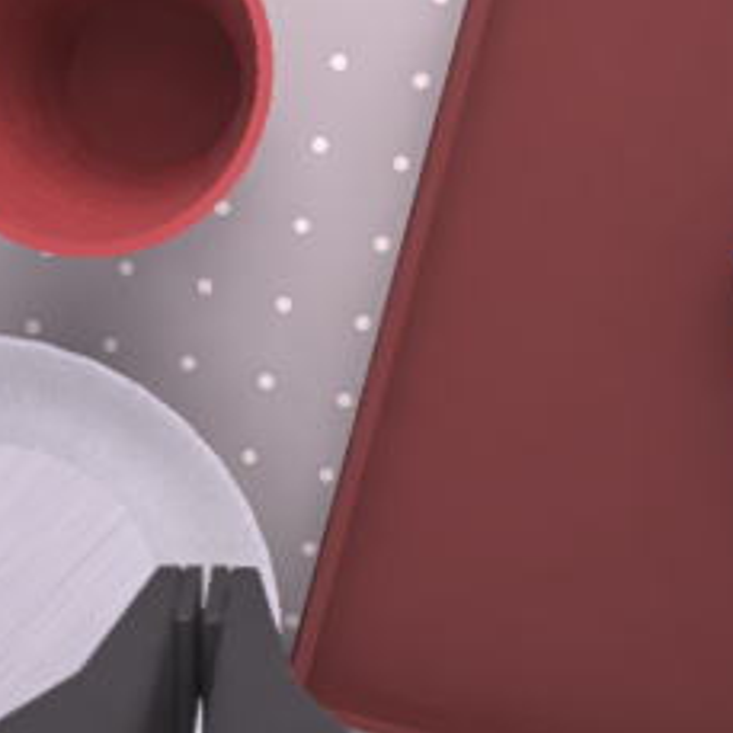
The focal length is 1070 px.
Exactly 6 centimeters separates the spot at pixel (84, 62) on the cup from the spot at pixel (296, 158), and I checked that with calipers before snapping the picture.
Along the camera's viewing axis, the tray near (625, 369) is 29 centimeters out.
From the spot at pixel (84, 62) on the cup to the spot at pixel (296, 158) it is 6 centimeters.
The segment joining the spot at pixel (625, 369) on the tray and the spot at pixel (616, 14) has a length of 9 centimeters.
